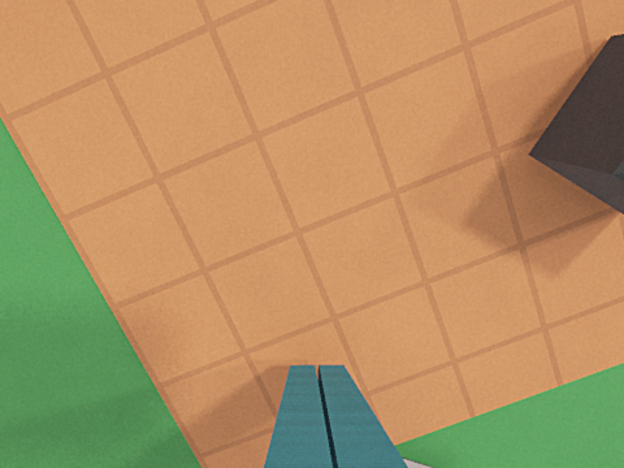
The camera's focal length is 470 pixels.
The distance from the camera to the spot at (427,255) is 10.1 centimeters.
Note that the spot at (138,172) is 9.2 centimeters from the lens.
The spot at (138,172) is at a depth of 9.2 centimeters.
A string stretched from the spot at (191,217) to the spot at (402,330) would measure 5.3 centimeters.
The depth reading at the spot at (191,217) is 9.6 centimeters.
